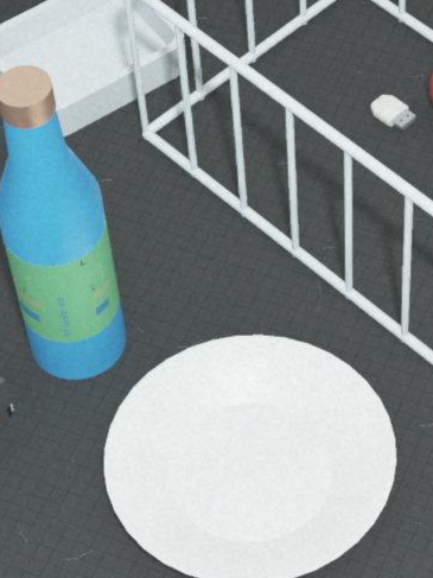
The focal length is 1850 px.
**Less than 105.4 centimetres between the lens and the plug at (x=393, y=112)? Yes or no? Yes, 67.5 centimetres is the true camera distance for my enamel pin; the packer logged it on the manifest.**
No.

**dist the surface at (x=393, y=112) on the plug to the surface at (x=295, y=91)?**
7.2 centimetres.

